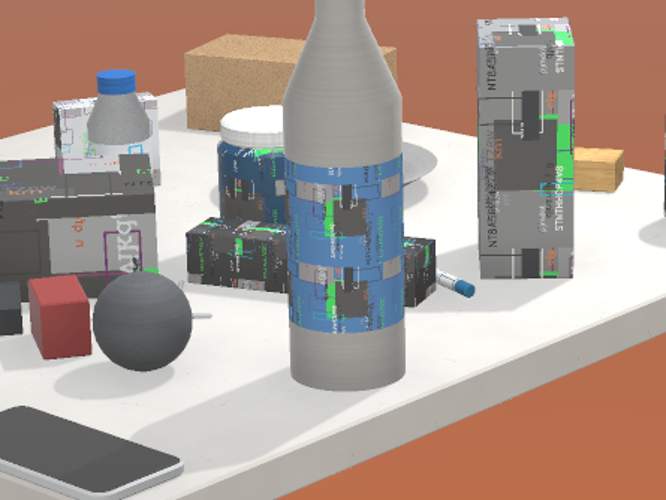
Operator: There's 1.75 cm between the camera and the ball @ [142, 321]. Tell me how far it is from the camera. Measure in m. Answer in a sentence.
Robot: Roughly 1.75 metres. The 1.75 cm figure must have the wrong number or unit.
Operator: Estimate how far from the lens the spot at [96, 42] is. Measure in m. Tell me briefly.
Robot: Roughly 6.95 metres from the viewpoint.
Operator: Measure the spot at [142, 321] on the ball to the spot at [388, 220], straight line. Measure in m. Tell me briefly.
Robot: Estimated: 0.17 metres.
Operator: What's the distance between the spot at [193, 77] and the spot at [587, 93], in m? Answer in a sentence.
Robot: It comes to 3.99 metres.
